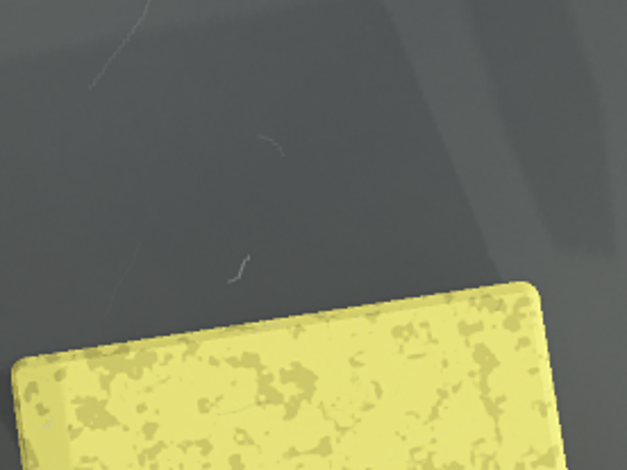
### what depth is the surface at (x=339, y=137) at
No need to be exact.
18 centimeters

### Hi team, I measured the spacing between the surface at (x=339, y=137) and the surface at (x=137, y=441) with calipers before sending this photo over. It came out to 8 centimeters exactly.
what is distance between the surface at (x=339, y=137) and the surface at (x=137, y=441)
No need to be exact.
8 centimeters

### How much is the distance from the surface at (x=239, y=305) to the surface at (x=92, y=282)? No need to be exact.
3 centimeters

